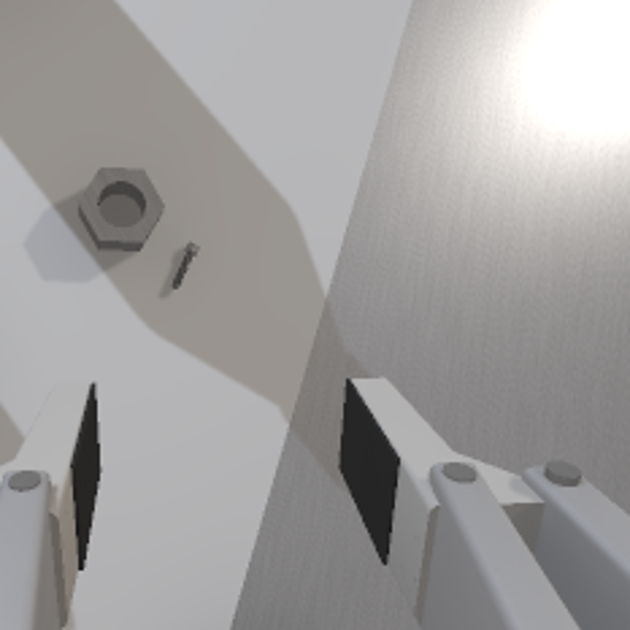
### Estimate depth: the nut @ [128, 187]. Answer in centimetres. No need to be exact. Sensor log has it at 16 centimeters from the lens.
16 centimeters

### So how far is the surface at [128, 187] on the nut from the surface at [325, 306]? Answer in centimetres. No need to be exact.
Approx. 6 centimeters

